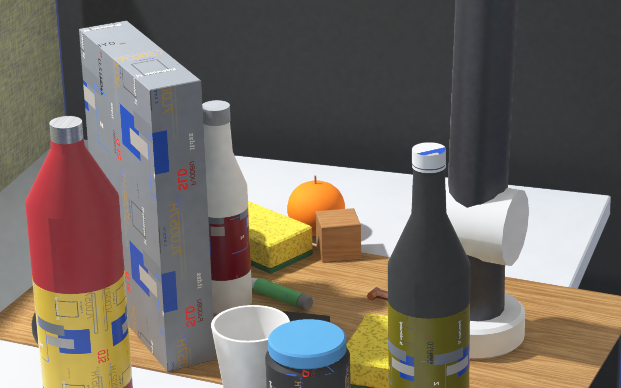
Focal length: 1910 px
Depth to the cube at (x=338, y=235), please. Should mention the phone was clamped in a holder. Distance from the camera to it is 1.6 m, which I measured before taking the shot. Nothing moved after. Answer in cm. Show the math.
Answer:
Distance from the camera = 160.0 cm (from the question)
There's nothing to calculate: the depth is 160.0 cm.
